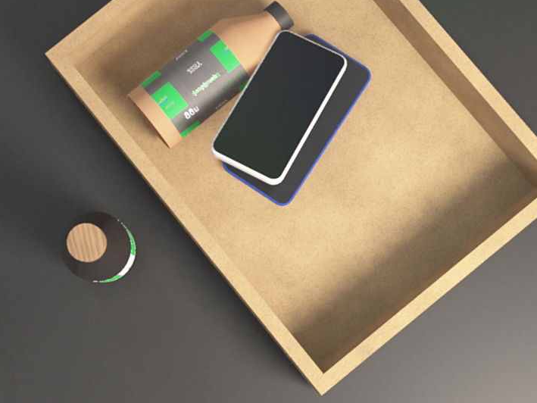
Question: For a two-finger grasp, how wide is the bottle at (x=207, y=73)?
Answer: 6.4 centimeters

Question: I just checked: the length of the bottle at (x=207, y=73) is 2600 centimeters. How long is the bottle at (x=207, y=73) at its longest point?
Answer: About 17.1 centimeters, going by the photo. Is 2600 centimeters a typo?

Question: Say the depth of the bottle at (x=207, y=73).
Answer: 113.9 centimeters

